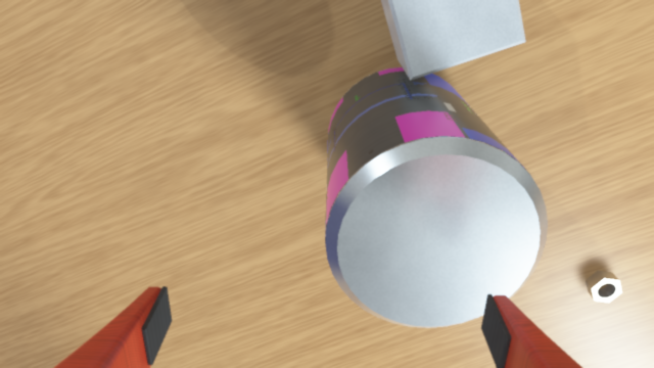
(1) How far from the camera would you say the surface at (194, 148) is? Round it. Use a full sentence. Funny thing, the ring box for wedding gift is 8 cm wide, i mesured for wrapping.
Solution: The surface at (194, 148) is at a depth of 27 cm.
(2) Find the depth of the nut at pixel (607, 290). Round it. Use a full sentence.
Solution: Seen from the camera, the nut at pixel (607, 290) lies at a depth of 30 cm.
